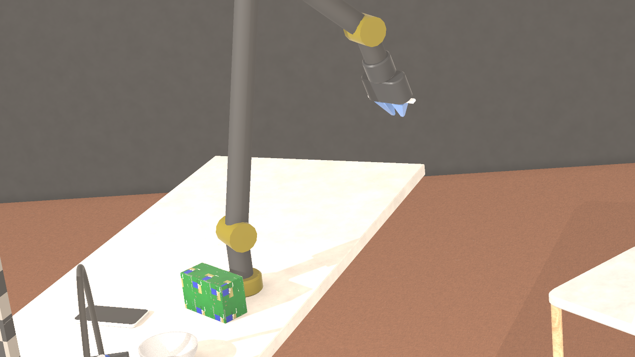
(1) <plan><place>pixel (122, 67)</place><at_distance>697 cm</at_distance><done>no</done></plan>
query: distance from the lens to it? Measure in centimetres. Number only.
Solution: 562
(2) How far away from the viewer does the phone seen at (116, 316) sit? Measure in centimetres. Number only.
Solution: 260
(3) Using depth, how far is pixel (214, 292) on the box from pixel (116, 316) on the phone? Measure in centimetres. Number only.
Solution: 22
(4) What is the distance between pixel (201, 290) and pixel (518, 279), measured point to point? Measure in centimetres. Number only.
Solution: 227
